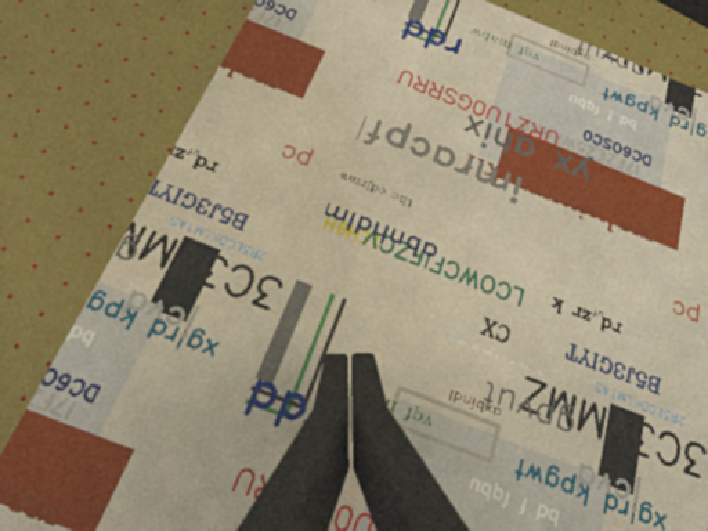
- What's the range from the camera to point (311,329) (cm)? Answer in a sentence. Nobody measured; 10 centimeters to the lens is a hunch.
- The camera is separated from point (311,329) by 14 centimeters.
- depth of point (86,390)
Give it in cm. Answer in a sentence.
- The distance between the lens and point (86,390) is 13 centimeters.
